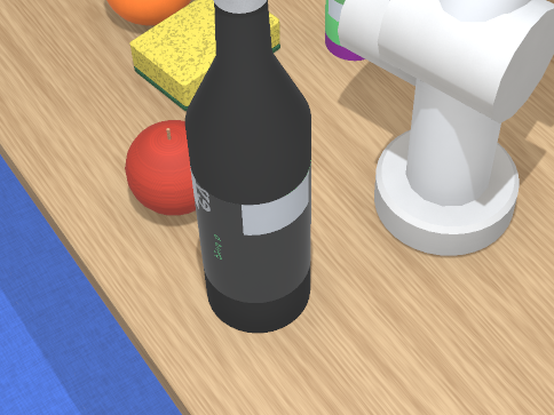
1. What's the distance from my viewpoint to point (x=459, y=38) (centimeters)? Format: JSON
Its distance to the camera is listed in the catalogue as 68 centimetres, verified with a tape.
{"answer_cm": 68}
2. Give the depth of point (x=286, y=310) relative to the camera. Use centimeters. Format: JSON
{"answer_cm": 77.7}
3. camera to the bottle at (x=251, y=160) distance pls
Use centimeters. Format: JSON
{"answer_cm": 64}
